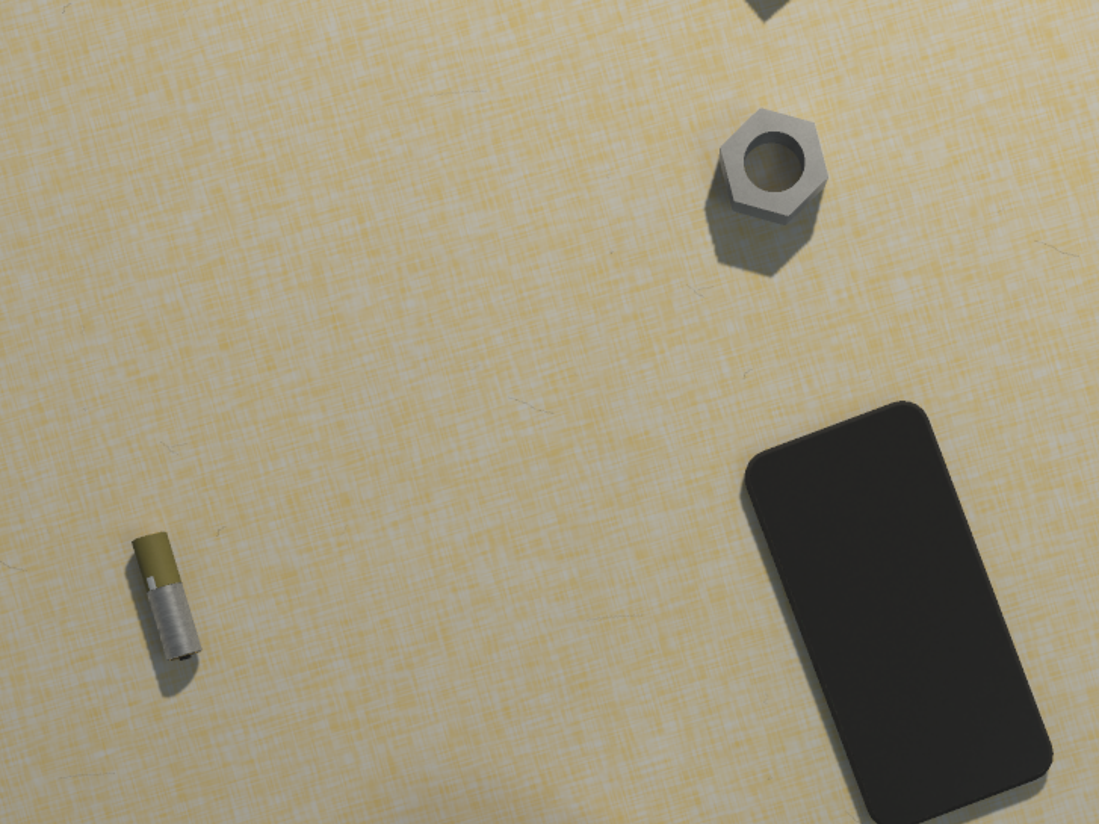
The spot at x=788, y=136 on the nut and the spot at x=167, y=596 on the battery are 12 in apart.
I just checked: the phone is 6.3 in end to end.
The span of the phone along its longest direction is 6.3 in.
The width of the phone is 3.1 in.
